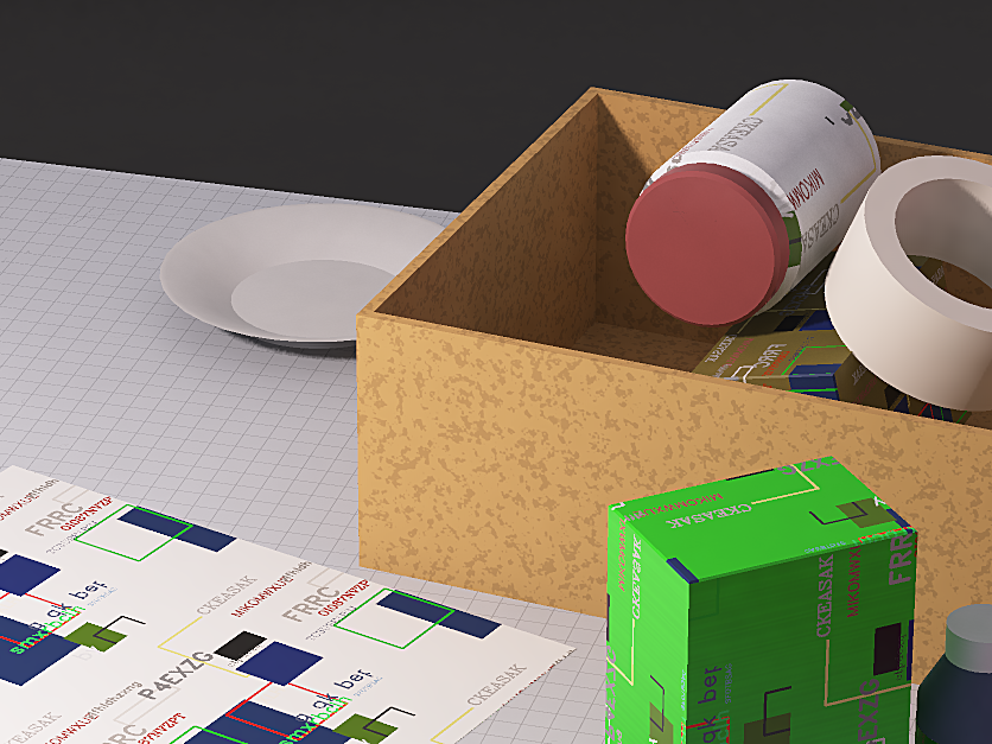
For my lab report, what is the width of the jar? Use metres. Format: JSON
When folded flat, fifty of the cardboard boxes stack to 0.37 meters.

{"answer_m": 0.08}

